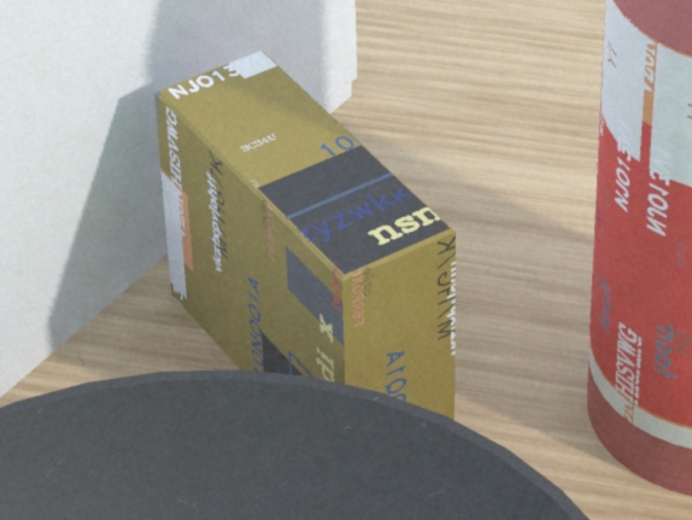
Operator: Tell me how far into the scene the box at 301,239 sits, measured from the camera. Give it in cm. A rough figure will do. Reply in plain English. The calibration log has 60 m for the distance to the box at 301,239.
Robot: About 60 cm, going by the photo. Is 60 m a typo?
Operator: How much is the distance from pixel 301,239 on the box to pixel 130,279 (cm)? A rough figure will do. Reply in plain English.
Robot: It's about 10 cm.
